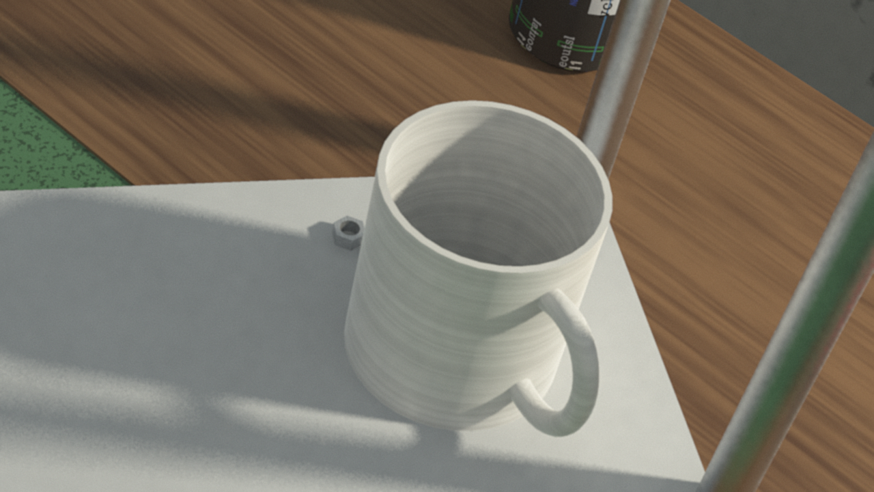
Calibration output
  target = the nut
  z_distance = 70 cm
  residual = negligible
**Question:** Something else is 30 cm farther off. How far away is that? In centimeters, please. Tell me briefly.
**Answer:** That comes to 100 cm.

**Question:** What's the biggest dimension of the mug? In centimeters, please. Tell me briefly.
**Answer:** The overall length of the mug works out to 12.4 cm.

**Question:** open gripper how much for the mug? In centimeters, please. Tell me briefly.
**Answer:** Measured across, the mug comes to 8.5 cm.

